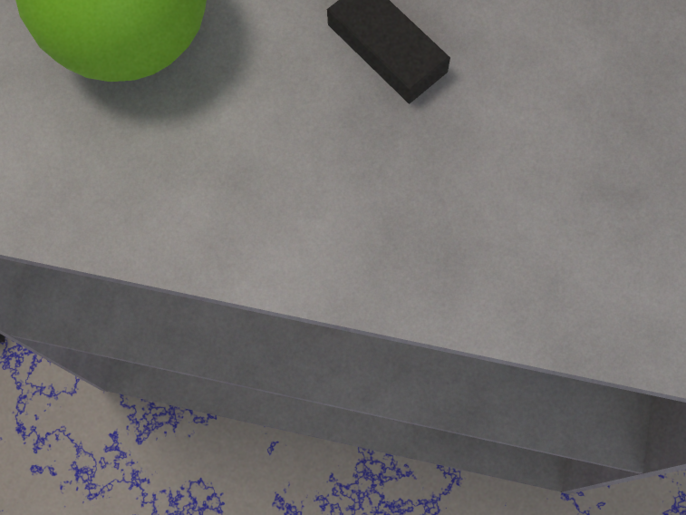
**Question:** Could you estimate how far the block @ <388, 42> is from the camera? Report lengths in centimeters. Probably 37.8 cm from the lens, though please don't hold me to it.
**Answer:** 40.5 cm

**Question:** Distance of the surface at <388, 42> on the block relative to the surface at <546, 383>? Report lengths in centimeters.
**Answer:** 31.7 cm

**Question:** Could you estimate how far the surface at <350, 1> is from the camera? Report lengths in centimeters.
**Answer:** 41.2 cm

